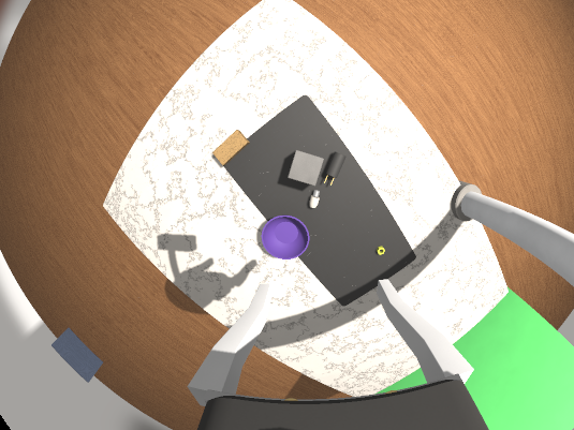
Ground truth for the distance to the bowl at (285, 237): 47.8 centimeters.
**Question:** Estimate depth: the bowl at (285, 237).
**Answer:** 47.8 centimeters

